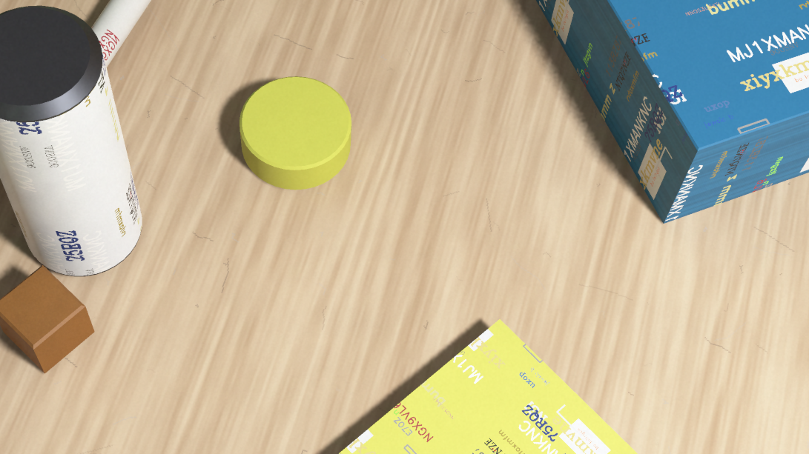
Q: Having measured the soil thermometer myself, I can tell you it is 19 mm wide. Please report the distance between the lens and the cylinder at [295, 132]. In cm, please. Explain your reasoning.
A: Real span: about 5.1 cm
Endpoints: (240, 132), (351, 132)
Apparent span = 351 - 240 = 111 px
Focal length: about 1330 px
Depth = focal length * real span / apparent span = 1330 * 5.1 / 111 = 61.1 cm
